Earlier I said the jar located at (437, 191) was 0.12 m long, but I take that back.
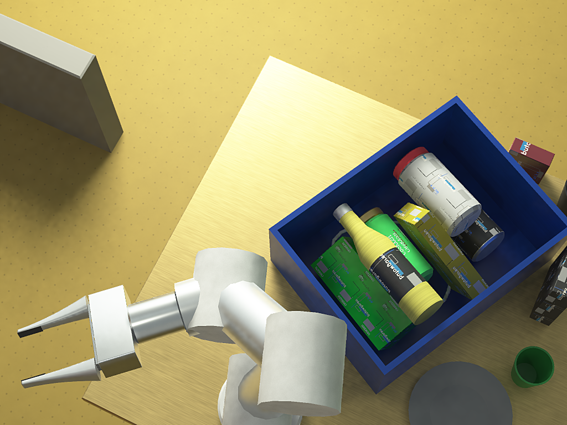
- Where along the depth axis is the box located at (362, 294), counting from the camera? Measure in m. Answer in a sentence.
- The z-distance from the camera to the box located at (362, 294) is 1.73 m.
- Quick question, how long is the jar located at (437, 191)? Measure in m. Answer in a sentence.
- The overall length of the jar located at (437, 191) works out to 0.16 m.
